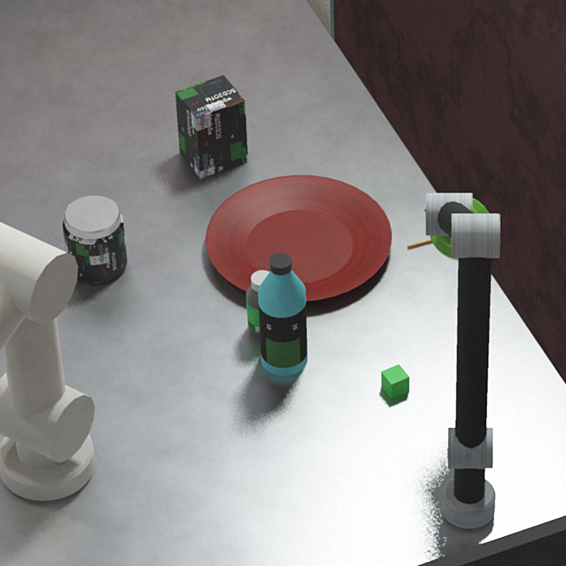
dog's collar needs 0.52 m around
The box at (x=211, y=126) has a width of 0.1 m.
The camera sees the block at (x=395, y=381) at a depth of 3.62 m.
